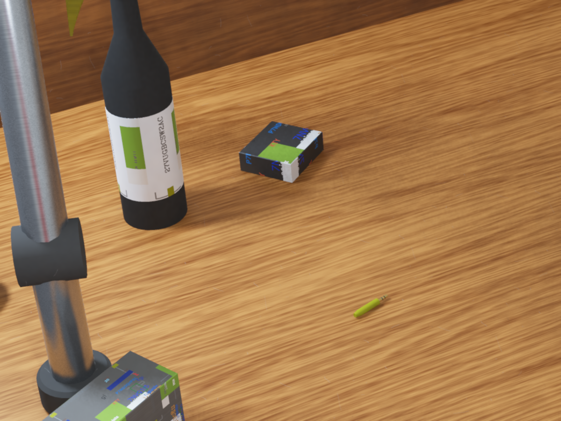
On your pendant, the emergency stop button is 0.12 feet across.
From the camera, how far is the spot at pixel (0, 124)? It's roughly 6.5 feet from the lens.
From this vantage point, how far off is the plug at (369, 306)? 4.9 feet from the camera.
